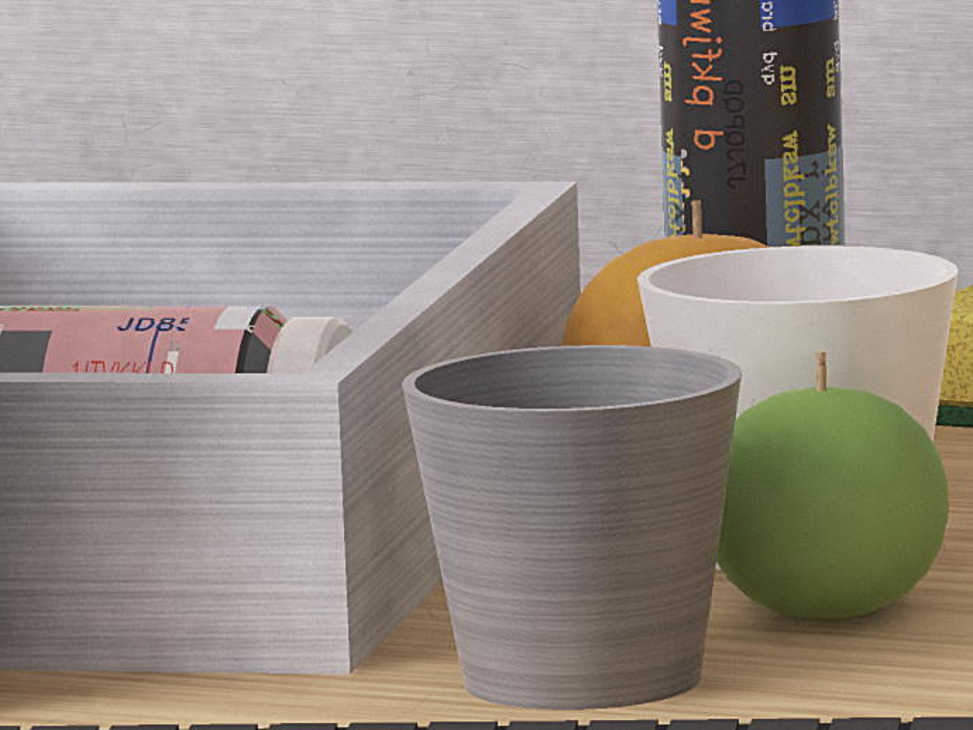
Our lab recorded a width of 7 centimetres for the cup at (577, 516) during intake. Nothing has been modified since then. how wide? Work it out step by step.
Physical size = 7.0 cm (as stated)
Answer: 7.0 cm
